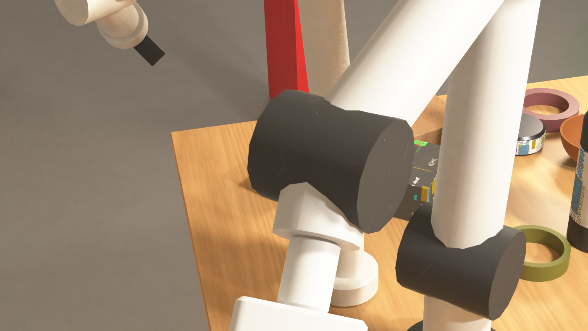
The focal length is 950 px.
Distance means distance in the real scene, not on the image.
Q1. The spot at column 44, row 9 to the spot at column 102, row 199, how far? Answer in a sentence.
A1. Taking depth into account, the spot at column 44, row 9 and the spot at column 102, row 199 are 141.9 cm apart.

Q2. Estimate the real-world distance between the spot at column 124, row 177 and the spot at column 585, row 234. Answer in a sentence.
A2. A string stretched from the spot at column 124, row 177 to the spot at column 585, row 234 would measure 167.9 cm.

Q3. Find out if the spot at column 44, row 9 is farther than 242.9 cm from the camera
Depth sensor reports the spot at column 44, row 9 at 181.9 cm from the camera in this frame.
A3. no

